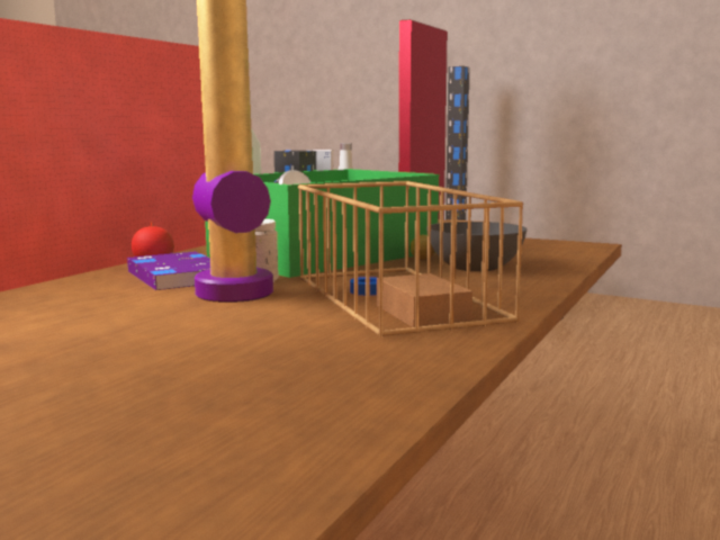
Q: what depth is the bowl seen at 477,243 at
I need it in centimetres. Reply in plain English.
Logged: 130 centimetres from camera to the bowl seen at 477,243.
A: The camera is 130 centimetres from the bowl seen at 477,243.
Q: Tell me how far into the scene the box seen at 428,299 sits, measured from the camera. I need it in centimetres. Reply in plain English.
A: The depth is 98.2 centimetres.
